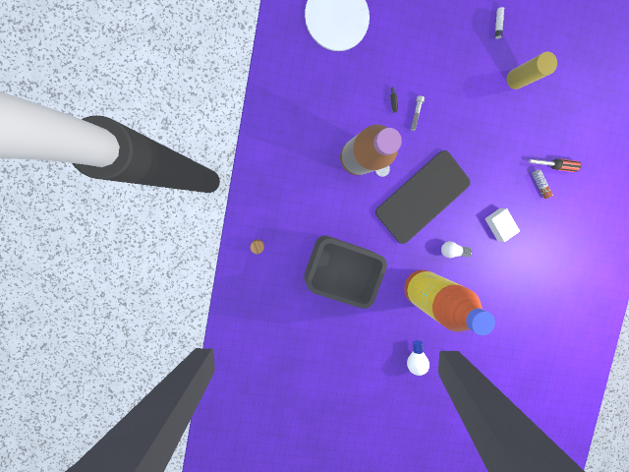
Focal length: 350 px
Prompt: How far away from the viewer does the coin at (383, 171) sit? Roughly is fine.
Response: approximately 56 cm

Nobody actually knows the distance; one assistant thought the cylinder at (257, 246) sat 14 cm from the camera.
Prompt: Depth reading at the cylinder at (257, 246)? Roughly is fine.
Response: approximately 53 cm

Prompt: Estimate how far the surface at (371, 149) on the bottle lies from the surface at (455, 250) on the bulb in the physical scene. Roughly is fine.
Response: approximately 25 cm

